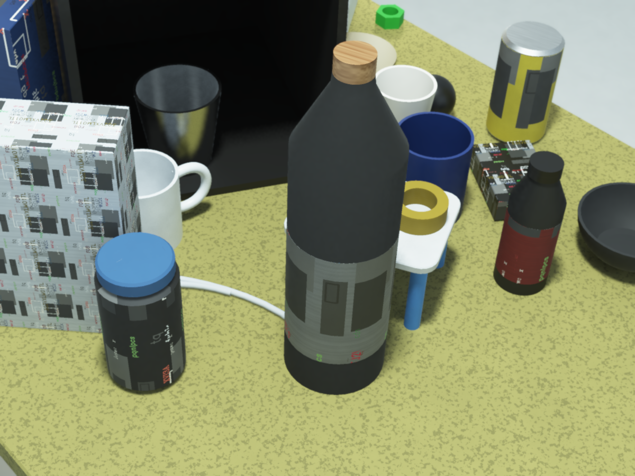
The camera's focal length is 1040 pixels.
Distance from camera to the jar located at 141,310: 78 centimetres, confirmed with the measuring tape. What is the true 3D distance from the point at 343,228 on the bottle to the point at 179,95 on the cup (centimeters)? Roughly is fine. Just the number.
38
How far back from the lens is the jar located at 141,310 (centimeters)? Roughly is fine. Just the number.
78
